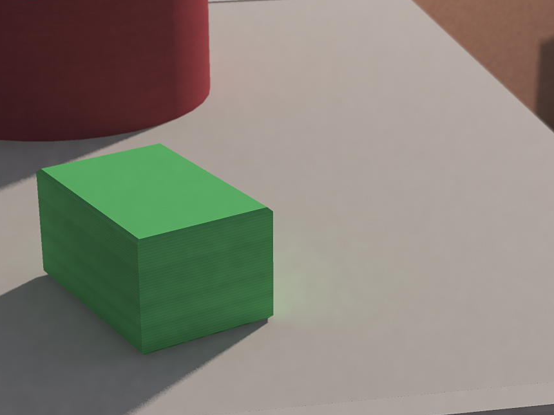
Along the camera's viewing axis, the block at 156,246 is 11 in out.
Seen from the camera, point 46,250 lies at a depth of 12 in.
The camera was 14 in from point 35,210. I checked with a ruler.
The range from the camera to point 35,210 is 14 in.
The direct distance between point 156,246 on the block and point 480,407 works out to 3 in.
